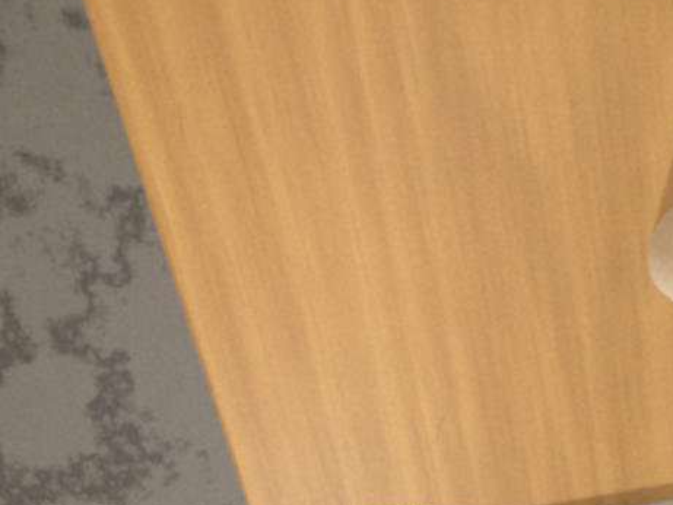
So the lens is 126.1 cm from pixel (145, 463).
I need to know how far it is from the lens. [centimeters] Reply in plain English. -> You said it's 126.1 centimeters.
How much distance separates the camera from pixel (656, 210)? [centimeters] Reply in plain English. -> That's 28.5 centimeters.
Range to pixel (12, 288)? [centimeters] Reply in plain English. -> 116.7 centimeters.
